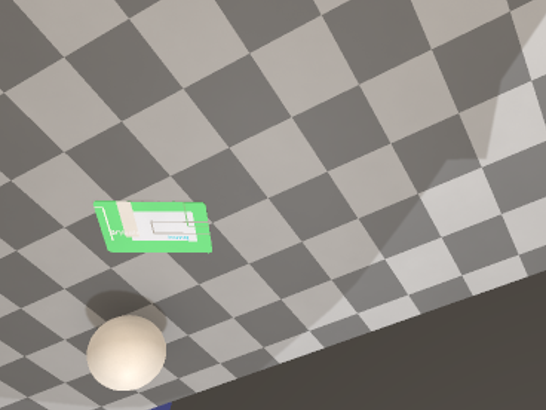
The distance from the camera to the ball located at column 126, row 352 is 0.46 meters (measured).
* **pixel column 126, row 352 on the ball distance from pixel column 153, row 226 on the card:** 0.105 meters
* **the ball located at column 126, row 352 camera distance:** 0.46 meters
